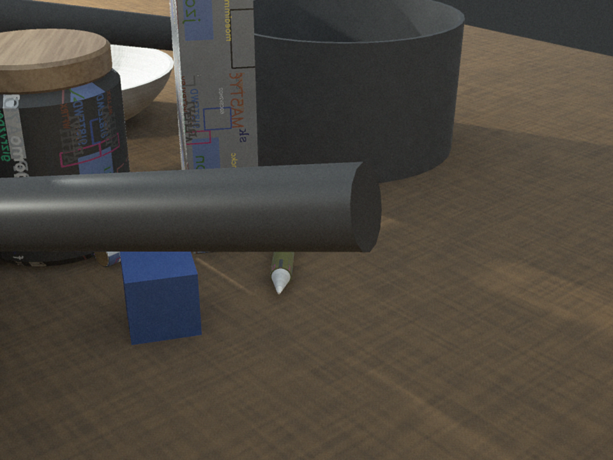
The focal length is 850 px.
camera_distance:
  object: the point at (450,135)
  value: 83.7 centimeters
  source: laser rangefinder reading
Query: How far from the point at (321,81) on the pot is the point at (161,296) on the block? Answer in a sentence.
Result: The distance from the point at (161,296) on the block to the point at (321,81) on the pot is 28.5 centimeters.
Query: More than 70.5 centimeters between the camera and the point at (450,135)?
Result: yep
